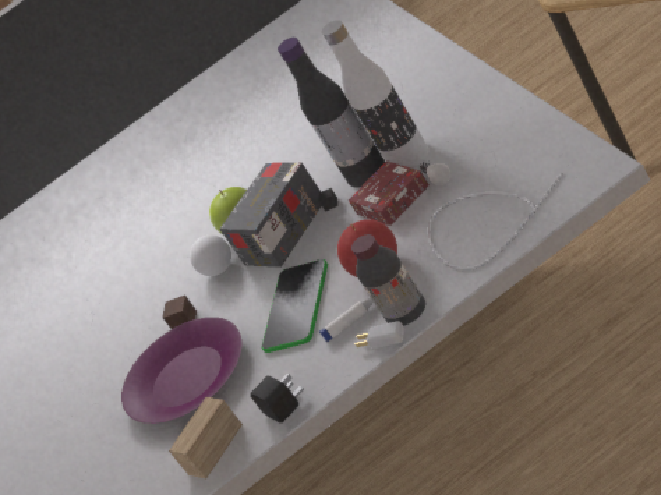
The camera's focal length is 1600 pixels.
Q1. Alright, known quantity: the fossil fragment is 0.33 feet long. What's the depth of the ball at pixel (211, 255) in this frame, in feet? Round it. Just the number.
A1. 7

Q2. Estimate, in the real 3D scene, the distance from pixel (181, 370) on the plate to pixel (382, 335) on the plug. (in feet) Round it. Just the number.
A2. 1

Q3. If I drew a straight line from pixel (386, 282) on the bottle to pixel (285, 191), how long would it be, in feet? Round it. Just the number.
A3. 1

